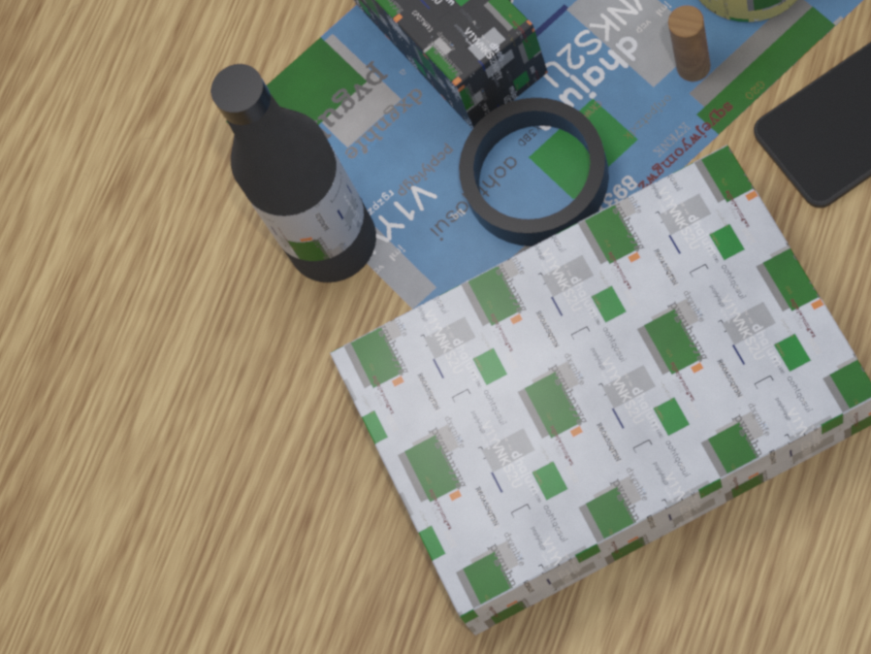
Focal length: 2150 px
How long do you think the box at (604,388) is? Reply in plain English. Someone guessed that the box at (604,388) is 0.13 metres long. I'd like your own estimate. I make the box at (604,388) about 0.28 metres.
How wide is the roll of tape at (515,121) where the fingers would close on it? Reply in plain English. Close to 0.09 metres.
